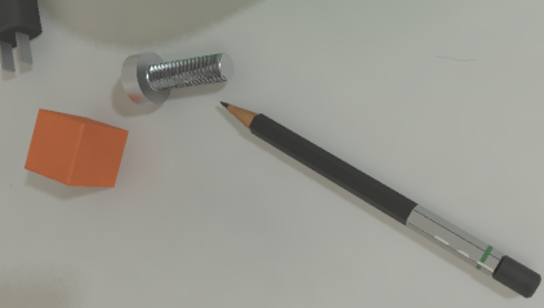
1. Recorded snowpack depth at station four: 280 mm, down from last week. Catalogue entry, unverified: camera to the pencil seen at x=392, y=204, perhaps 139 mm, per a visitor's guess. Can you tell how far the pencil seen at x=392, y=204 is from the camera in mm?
Roughly 182 mm.
